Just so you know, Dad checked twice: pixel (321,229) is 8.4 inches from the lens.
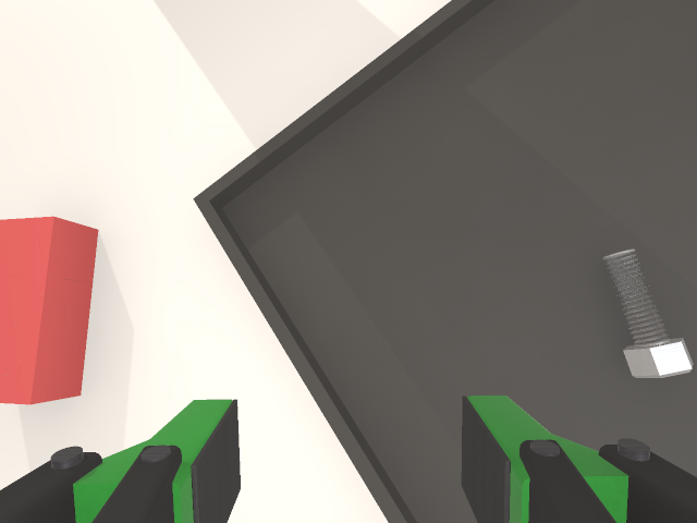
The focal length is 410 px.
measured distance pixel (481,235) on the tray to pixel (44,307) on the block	8.7 inches.
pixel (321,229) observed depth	8.4 inches.
